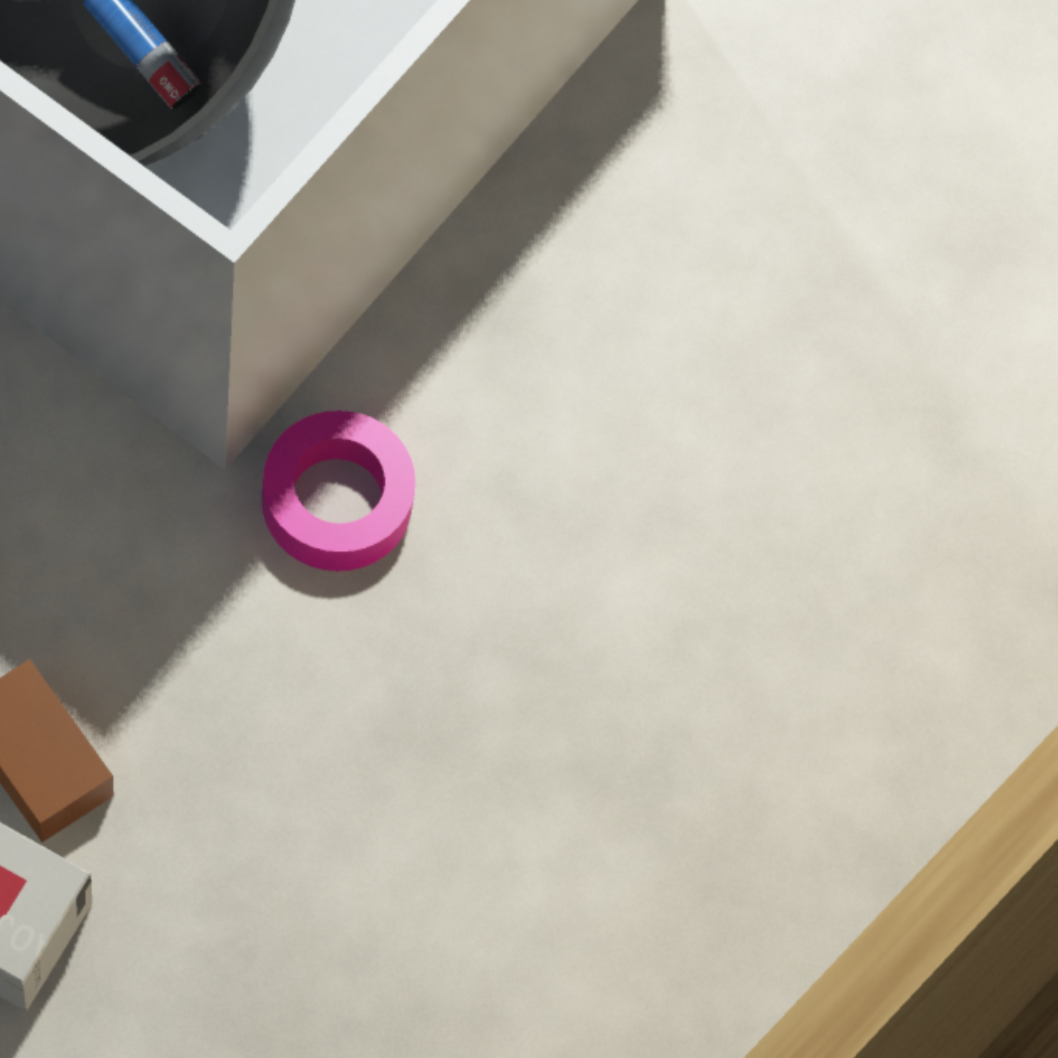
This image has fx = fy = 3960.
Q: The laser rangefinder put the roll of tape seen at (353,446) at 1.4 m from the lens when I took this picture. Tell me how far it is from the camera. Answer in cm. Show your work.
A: Distance from the camera ≈ 140.0 cm (from the question)
No estimate is needed, so the answer is 140.0 cm.
